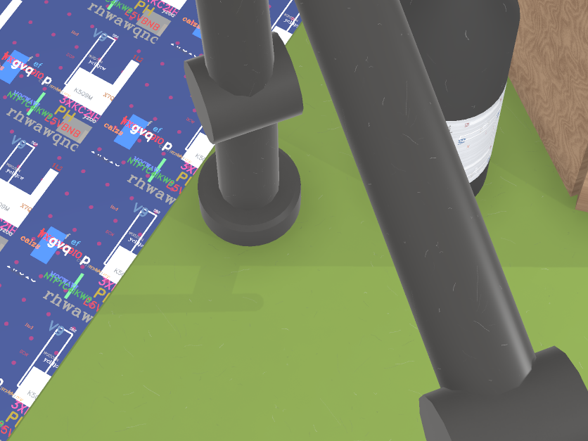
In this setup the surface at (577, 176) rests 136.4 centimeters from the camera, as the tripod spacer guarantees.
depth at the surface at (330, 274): 136.9 centimeters
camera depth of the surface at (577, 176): 136.4 centimeters
